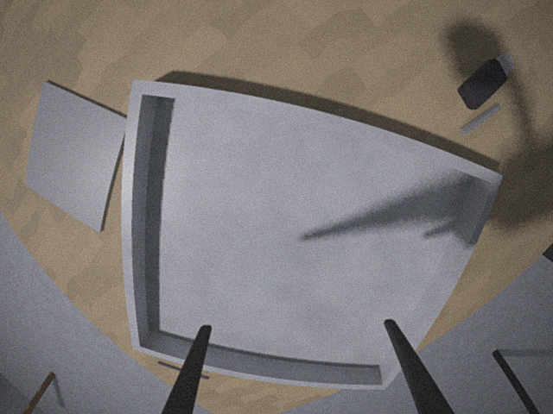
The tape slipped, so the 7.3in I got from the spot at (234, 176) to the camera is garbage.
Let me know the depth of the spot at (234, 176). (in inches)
6.8in
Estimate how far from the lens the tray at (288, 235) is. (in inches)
7.3in
